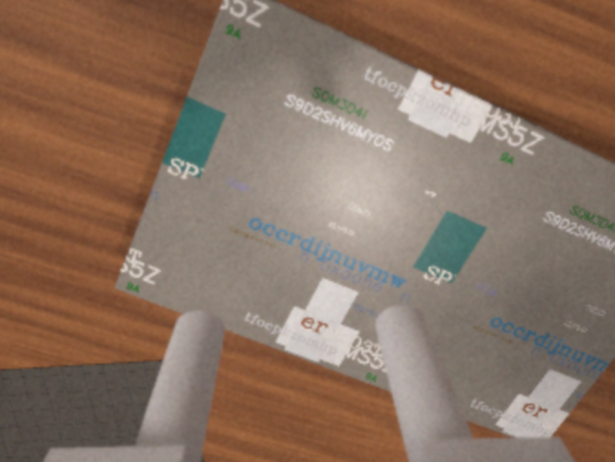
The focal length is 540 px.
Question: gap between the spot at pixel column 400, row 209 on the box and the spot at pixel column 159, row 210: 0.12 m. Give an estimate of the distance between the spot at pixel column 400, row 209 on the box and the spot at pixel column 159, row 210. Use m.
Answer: 0.12 m

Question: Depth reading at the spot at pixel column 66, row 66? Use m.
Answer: Approximately 0.262 m

